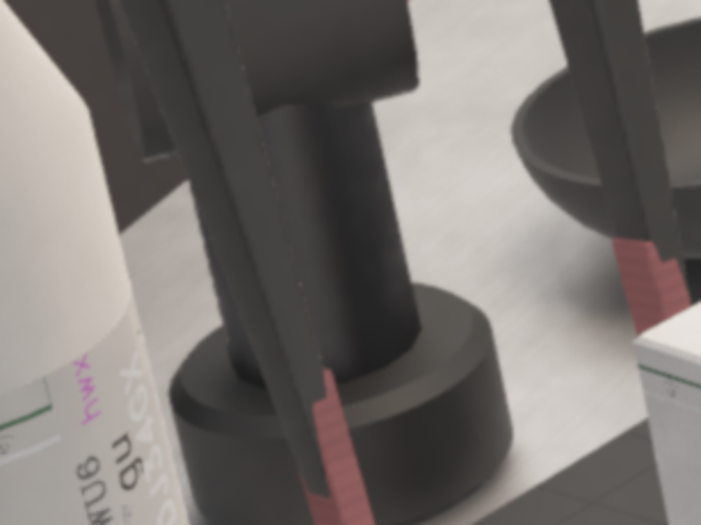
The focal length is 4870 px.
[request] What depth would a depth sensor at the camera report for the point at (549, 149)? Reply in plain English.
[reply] The point at (549, 149) is at a depth of 1277 mm.
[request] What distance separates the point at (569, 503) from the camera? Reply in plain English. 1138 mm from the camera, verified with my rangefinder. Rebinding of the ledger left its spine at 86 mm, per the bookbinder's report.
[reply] The distance between the lens and the point at (569, 503) is 1138 mm.
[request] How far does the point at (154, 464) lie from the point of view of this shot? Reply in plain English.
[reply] Relative to the camera, the point at (154, 464) sits at a depth of 921 mm.
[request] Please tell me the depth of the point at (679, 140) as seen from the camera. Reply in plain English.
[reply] The point at (679, 140) sits 1300 mm from the camera.
